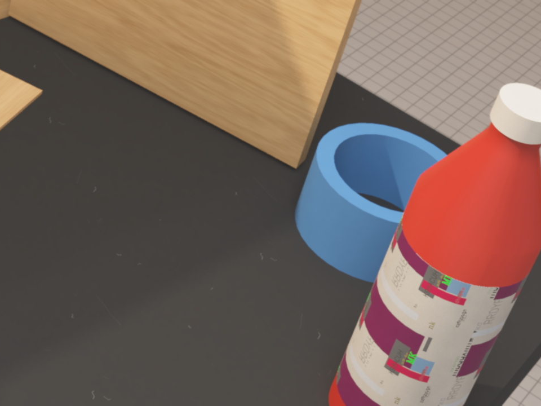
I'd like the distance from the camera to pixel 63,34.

101.8 cm.

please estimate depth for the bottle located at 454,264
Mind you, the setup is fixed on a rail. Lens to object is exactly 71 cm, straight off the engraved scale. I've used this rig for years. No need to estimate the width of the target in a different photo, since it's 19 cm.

71 cm.

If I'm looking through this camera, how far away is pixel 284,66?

92.7 cm.

